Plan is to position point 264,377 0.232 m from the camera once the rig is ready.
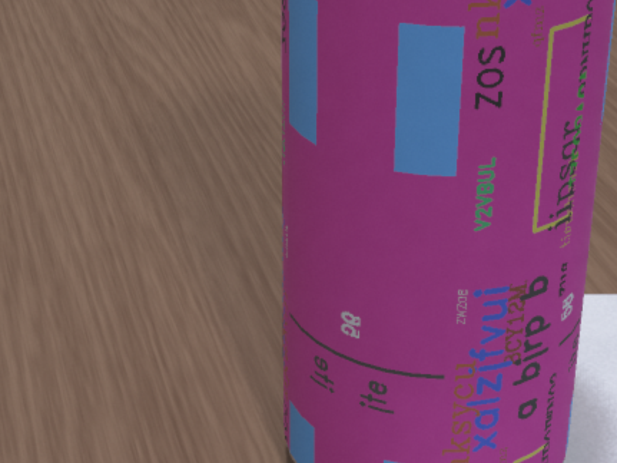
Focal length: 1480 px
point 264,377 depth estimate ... 0.306 m
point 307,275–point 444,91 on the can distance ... 0.046 m
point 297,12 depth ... 0.228 m
